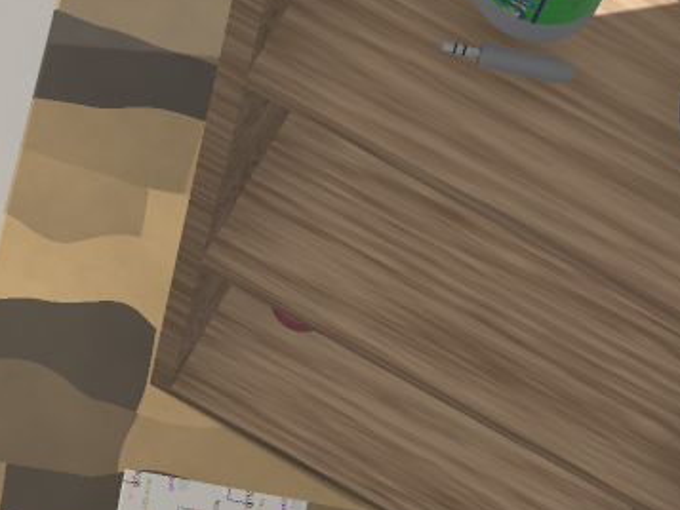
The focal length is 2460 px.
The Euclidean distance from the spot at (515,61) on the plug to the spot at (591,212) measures 6.1 cm.
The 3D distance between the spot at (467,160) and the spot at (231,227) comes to 22.3 cm.
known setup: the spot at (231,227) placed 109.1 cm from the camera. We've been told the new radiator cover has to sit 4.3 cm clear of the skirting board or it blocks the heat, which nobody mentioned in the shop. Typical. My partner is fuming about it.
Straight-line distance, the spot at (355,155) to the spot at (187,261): 9 cm.
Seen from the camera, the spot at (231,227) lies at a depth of 109.1 cm.
